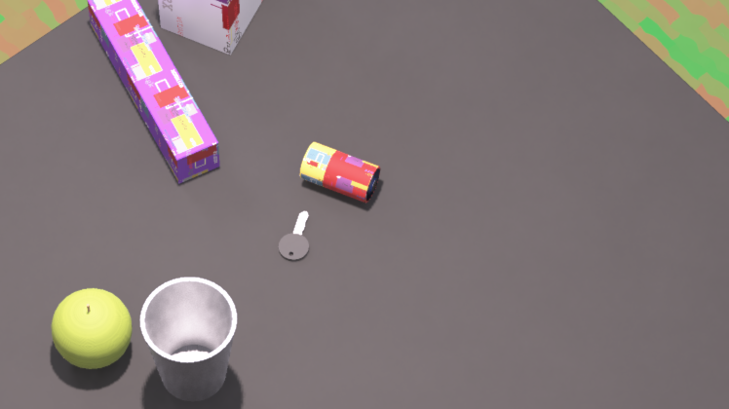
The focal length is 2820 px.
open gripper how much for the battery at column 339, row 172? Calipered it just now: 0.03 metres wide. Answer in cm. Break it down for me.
True size ≈ 3.0 cm, as given
So the width is 3.0 cm.
